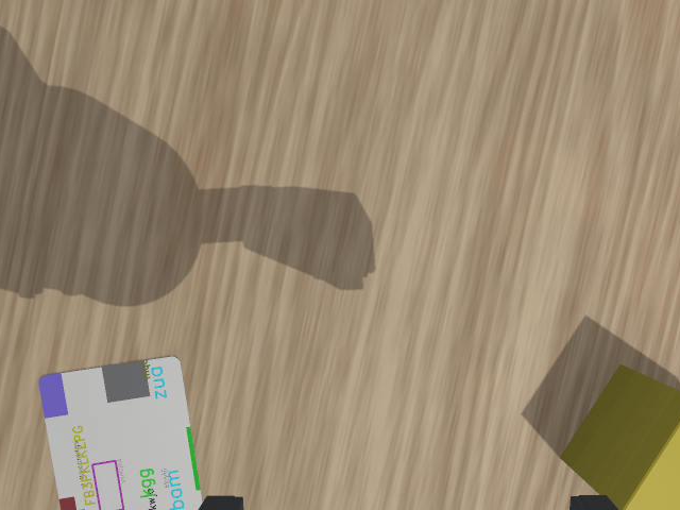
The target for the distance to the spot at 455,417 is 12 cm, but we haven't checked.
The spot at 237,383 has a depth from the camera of 23 cm.
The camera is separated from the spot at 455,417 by 24 cm.
